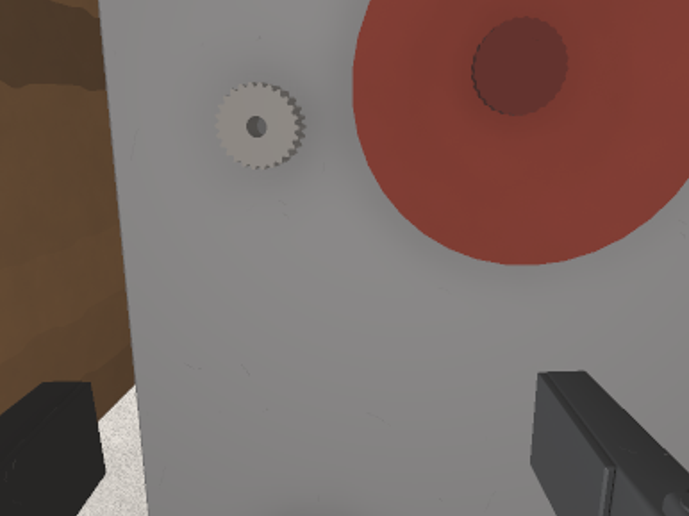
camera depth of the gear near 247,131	284 mm
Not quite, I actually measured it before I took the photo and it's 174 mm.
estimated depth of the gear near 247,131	174 mm
